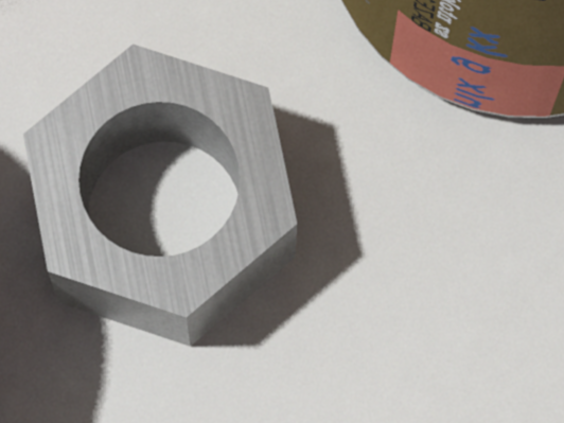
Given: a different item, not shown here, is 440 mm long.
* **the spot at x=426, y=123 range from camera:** 391 mm
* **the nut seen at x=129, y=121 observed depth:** 375 mm
